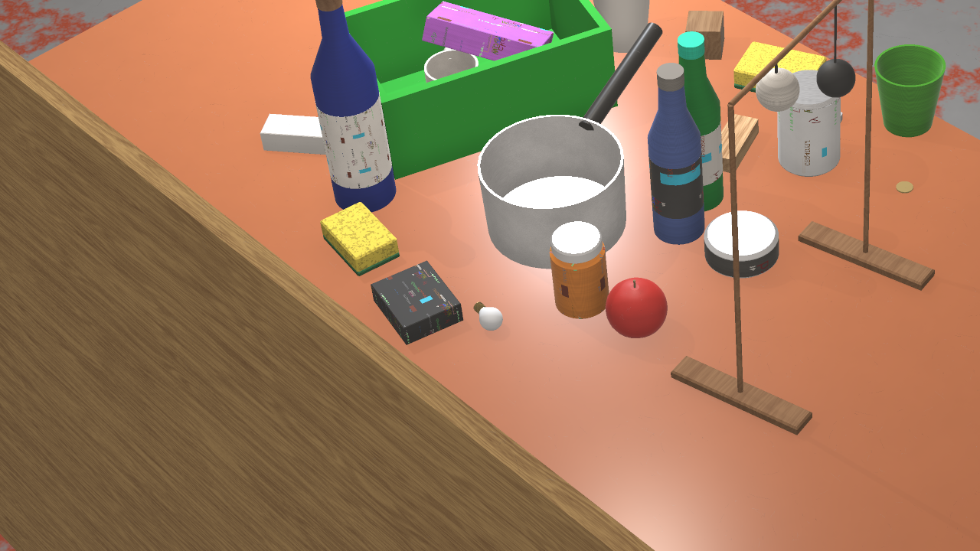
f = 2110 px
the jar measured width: 0.2 feet
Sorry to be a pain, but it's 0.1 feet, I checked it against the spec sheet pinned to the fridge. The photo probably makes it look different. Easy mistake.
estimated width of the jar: 0.1 feet
